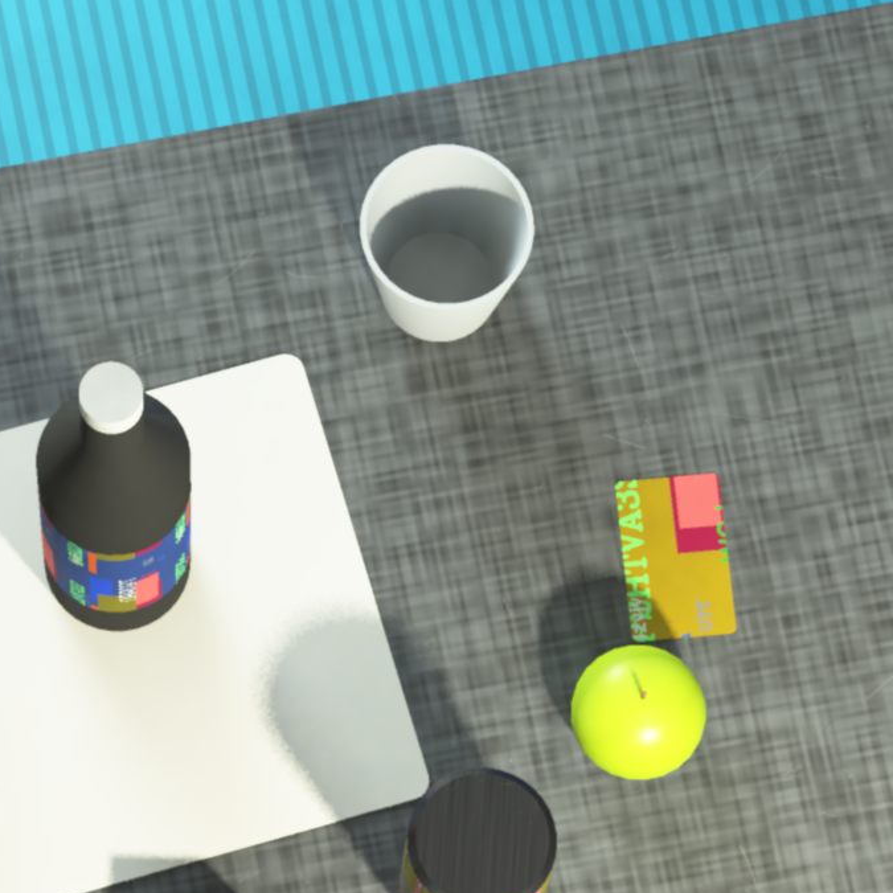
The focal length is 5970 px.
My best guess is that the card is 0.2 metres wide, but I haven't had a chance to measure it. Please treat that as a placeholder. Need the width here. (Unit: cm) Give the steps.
Distance from the camera ~ 309.0 cm
Edge pixels: (625, 563), (726, 551)
Apparent size = sqrt((726 - 625)**2 + (563 - 551)**2) = 102 px
Physical size = distance from the camera * apparent size / focal length = 309.0 * 102 / 5970 = 5.3 cm
